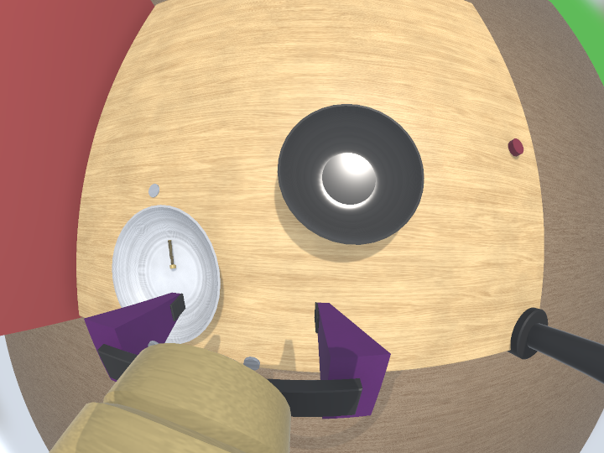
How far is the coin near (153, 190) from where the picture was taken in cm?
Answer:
31.8 cm
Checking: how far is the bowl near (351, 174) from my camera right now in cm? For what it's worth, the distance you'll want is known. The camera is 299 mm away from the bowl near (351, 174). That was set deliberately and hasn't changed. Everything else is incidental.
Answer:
29.9 cm
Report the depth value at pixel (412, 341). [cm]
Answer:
27.8 cm
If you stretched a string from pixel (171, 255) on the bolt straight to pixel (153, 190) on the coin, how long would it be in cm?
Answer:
10.6 cm
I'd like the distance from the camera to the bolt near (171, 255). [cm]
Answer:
29.9 cm
